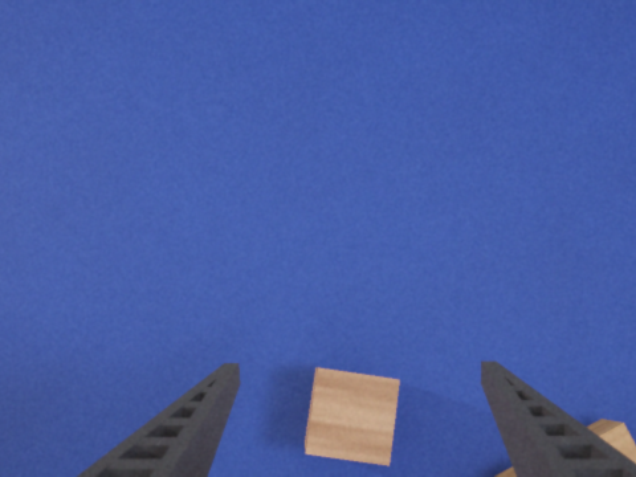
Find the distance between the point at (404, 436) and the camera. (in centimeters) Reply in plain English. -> I'd say 27.1 centimeters.
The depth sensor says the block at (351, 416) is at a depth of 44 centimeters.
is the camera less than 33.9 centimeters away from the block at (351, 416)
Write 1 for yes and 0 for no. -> 0
